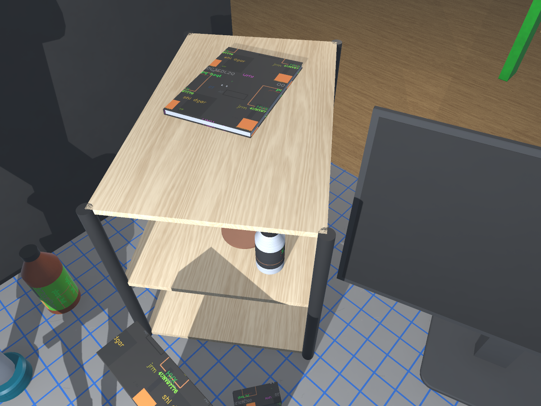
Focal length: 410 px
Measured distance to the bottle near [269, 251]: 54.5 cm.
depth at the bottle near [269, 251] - 54.5 cm
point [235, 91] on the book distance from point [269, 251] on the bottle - 24.4 cm
